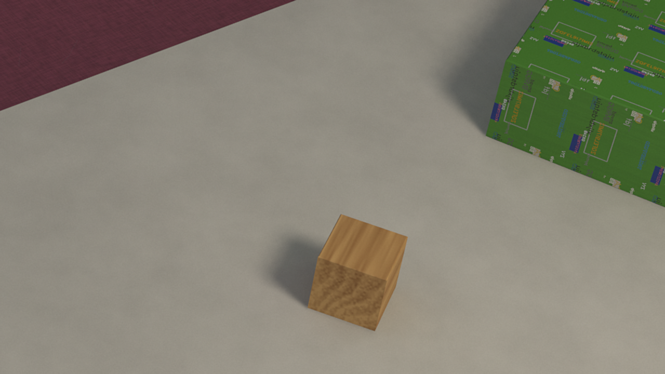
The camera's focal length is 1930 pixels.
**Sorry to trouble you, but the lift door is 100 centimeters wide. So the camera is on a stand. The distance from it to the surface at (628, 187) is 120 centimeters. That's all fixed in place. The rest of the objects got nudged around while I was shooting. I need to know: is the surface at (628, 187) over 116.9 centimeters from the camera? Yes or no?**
yes

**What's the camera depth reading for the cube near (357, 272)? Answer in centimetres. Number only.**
105.2

